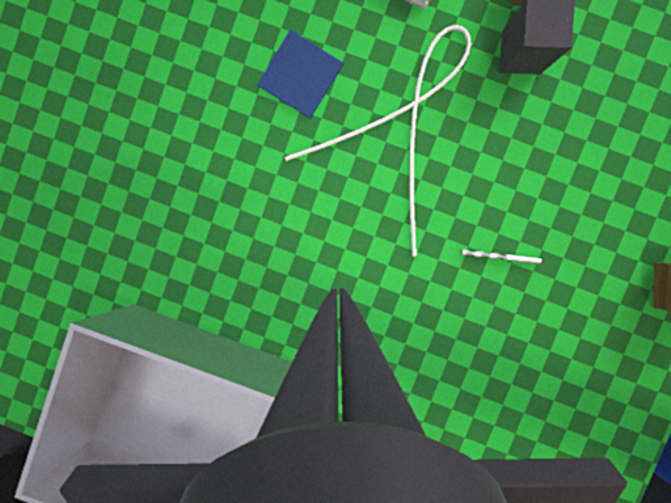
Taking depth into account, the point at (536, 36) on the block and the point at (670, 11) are 19 cm apart.
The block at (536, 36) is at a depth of 29 cm.
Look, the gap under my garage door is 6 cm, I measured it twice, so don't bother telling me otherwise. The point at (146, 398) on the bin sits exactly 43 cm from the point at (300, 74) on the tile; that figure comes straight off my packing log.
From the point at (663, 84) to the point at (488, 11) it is 21 cm.
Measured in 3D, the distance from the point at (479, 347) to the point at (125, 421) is 44 cm.
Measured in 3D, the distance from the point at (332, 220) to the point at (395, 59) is 20 cm.
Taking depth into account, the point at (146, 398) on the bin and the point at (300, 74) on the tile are 43 cm apart.
